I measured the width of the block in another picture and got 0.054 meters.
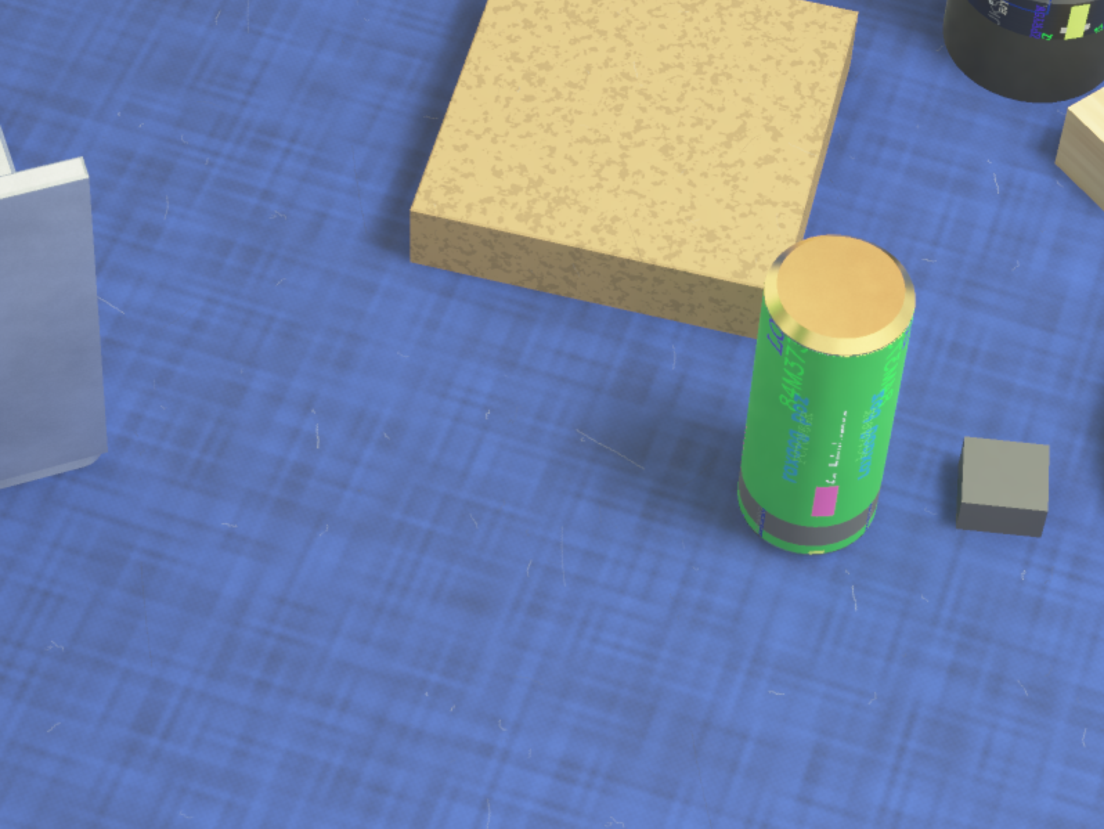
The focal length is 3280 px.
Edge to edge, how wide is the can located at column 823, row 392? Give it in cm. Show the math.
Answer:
Depth ~ 116.6 cm
Edges: (752, 385), (896, 404)
Size in pixels = sqrt((896 - 752)**2 + (404 - 385)**2) = 145 px
Actual size = depth * size in pixels / focal length = 116.6 * 145 / 3280 = 5.2 cm
